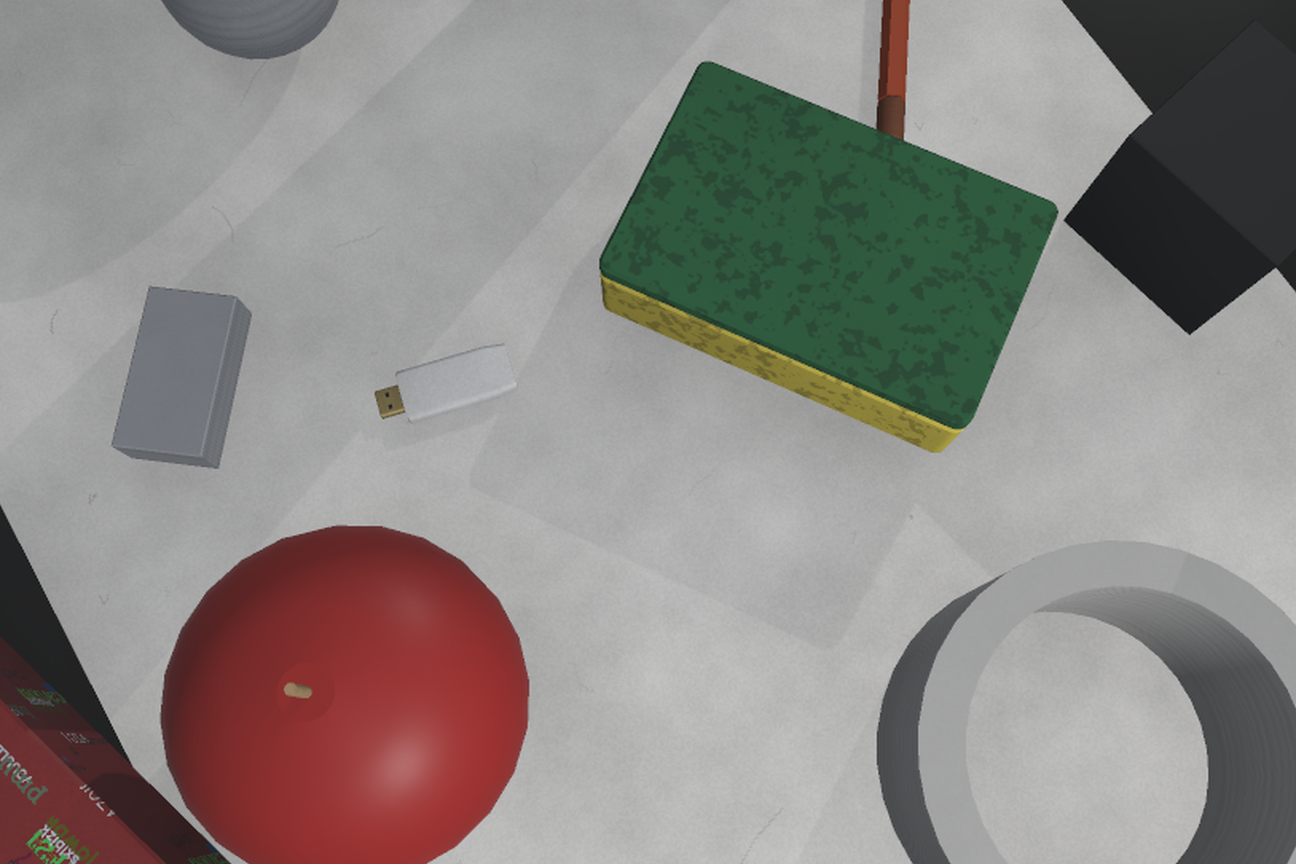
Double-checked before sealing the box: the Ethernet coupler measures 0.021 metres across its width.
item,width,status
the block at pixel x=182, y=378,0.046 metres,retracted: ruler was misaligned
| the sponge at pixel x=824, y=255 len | 0.104 metres |
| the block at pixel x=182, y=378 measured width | 0.027 metres |
